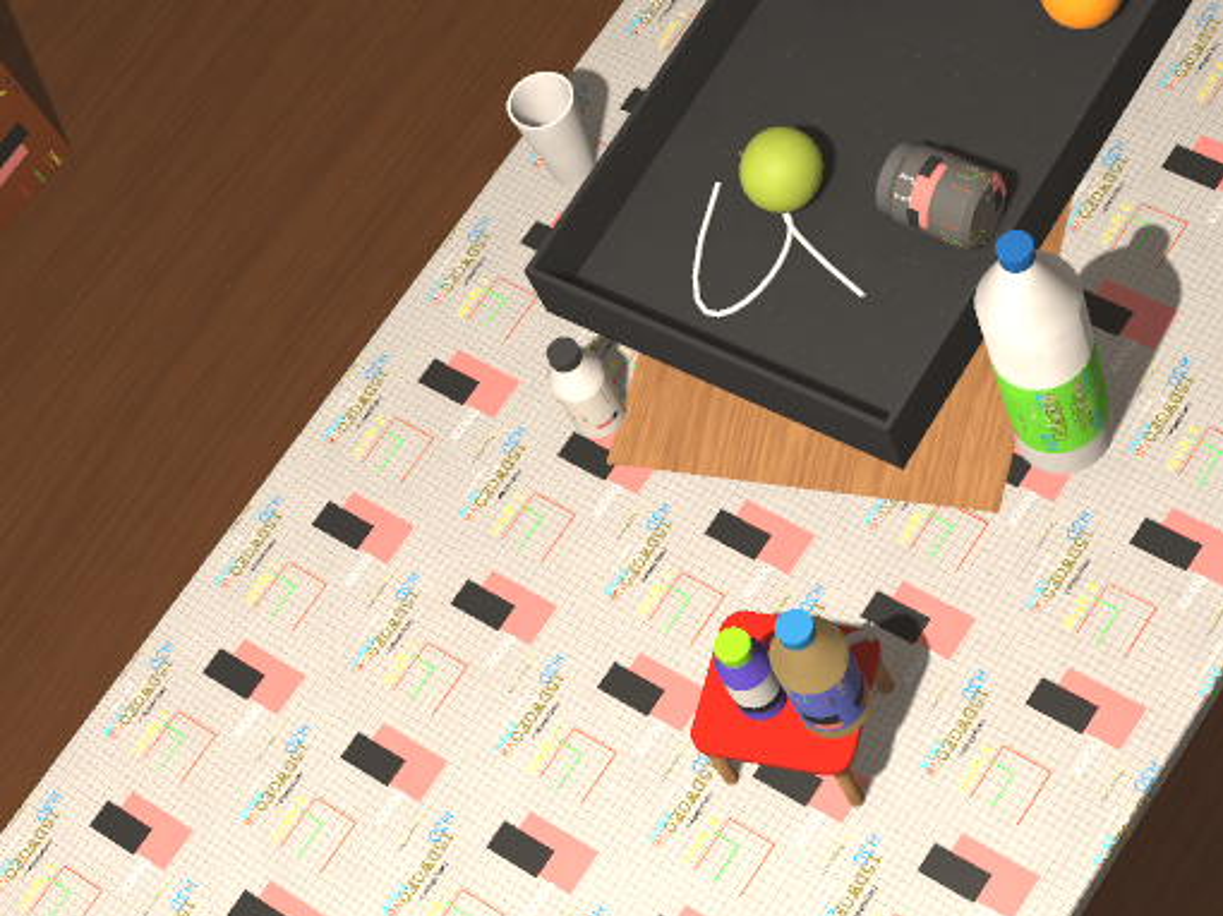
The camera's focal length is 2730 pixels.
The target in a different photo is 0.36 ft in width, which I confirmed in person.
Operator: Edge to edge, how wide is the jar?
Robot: Around 0.2 ft
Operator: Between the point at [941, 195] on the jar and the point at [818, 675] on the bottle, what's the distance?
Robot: Around 1.8 ft
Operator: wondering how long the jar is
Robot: Around 0.4 ft
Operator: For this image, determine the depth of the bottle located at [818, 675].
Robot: Around 7 ft
